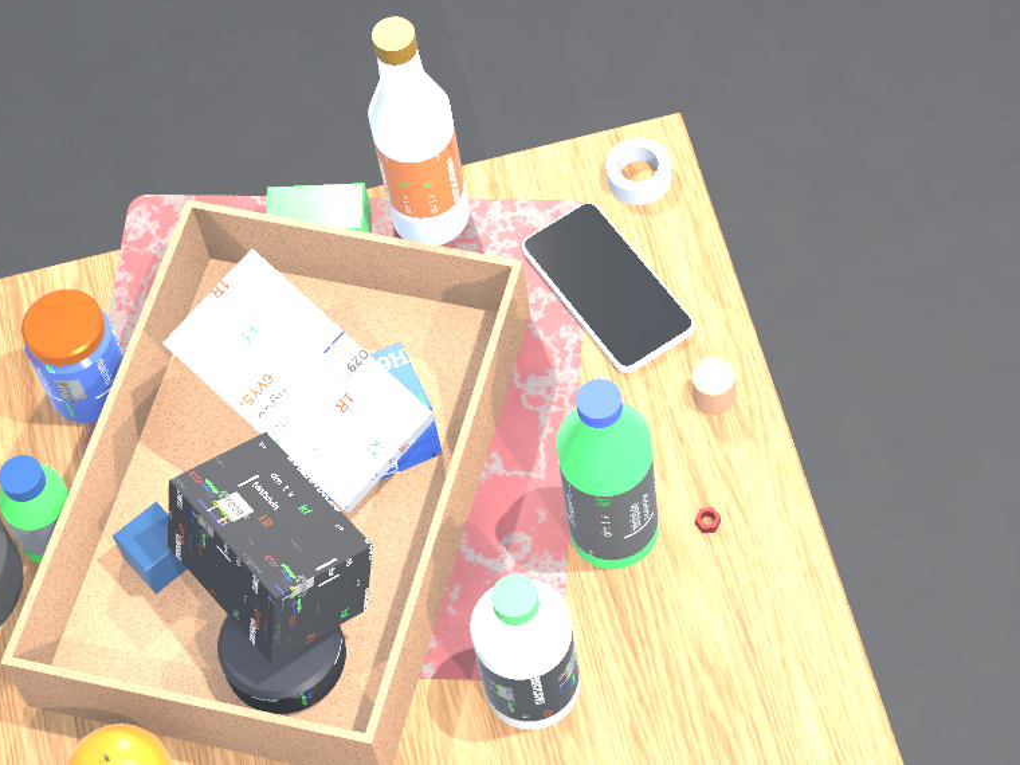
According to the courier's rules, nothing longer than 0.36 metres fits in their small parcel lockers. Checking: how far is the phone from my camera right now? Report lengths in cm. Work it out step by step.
Actual size ≈ 6.9 cm
Edges: (573, 315), (642, 259)
Size in the image = √((642 - 573)² + (315 - 259)²) = 89 px
Focal length ≈ 2530 px
Distance from the camera = focal length · actual size / size in the image = 2530 · 6.9 / 89 = 196.1 cm
